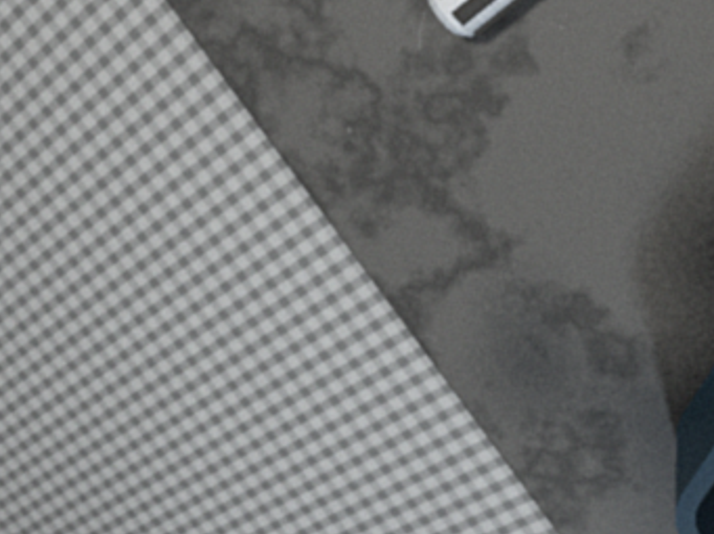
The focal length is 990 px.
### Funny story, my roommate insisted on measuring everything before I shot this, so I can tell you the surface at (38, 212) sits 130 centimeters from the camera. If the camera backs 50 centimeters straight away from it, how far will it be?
180 centimeters

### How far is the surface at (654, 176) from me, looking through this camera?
about 34 centimeters

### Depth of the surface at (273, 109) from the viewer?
about 37.3 centimeters

